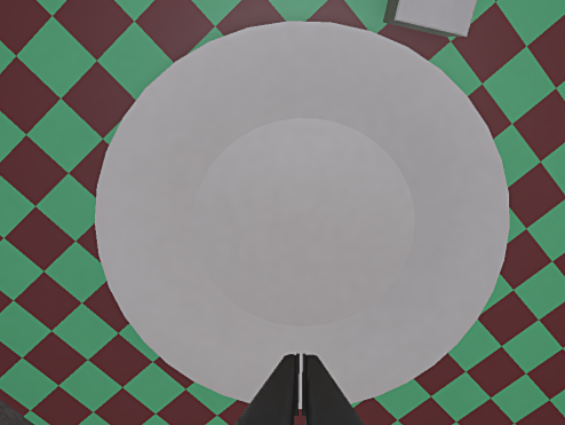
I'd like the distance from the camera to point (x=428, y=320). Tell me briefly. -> Around 0.279 m.
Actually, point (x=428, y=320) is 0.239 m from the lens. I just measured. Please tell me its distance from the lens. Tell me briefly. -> The camera is 0.239 m from point (x=428, y=320).
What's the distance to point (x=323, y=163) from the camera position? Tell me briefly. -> The depth is 0.224 m.
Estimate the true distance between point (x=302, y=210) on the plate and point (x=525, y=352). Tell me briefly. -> Straight line: 0.144 m.
